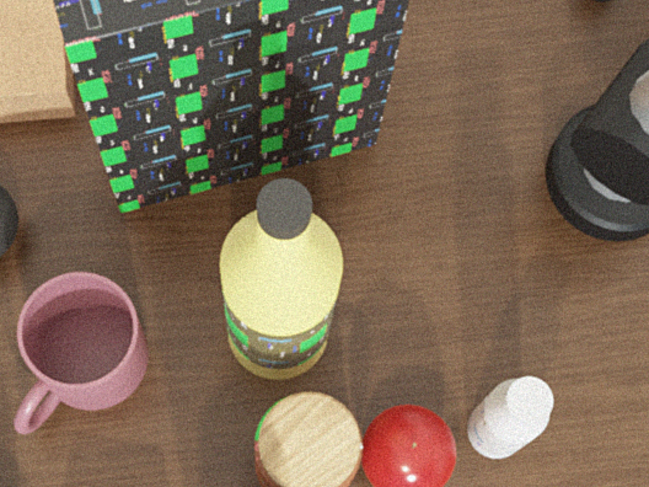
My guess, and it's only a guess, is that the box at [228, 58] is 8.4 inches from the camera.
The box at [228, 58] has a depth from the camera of 31.5 inches.
